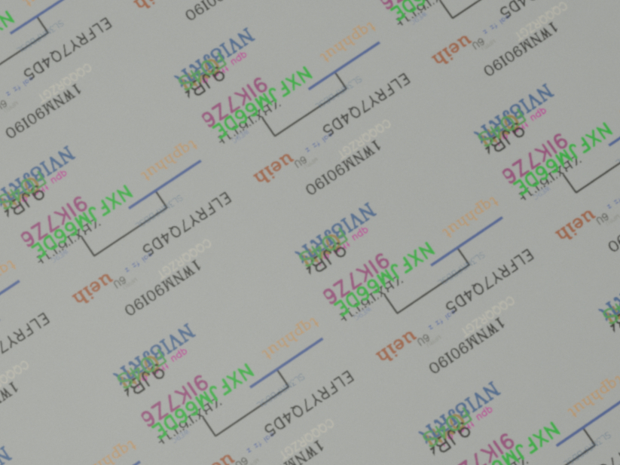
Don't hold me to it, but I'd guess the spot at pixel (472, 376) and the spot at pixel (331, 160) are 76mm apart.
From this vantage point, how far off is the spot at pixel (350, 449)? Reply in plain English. Close to 611mm.
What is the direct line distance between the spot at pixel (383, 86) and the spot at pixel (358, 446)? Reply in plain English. Roughly 92mm in a straight line.
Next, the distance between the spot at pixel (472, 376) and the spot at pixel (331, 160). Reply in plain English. ~66mm
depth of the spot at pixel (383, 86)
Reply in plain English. Approximately 627mm.
